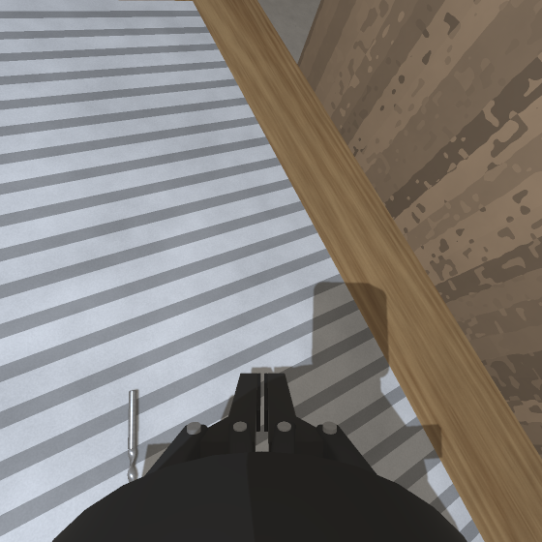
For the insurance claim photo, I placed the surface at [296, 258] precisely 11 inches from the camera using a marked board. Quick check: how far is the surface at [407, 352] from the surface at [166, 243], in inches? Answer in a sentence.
It comes to 8.5 inches.
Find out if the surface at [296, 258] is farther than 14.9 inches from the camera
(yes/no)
No
